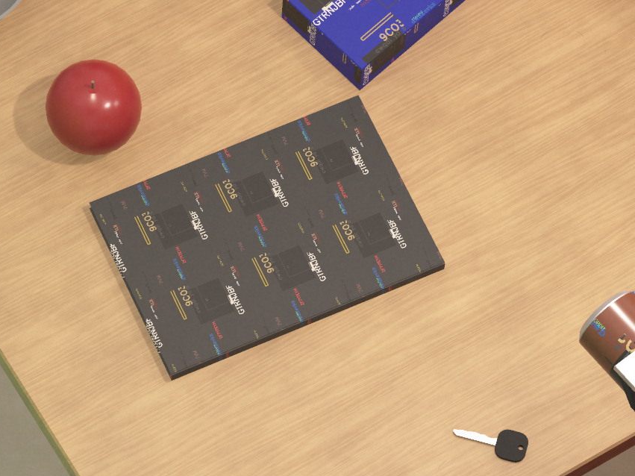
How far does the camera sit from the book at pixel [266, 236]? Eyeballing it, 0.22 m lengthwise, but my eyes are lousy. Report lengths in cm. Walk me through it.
Physical span ≈ 23.5 cm
Edges: (129, 292), (401, 180)
Span in the image = √((401 - 129)² + (292 - 180)²) = 294 px
Focal length ≈ 3720 px
Distance from the camera = focal length · physical span / span in the image = 3720 · 23.5 / 294 = 297.3 cm
